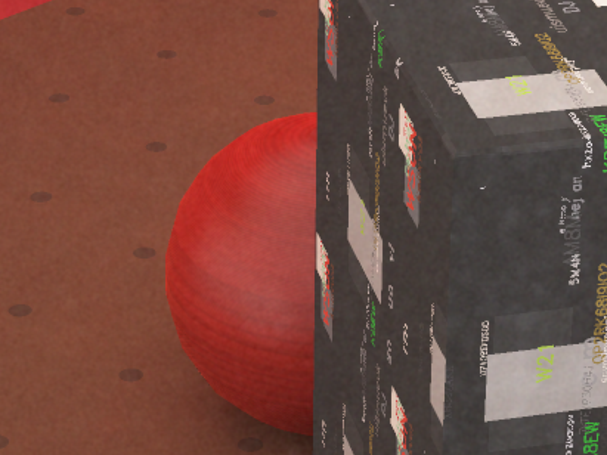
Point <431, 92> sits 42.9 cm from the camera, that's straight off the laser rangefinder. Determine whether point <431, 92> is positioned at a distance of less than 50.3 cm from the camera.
Yes

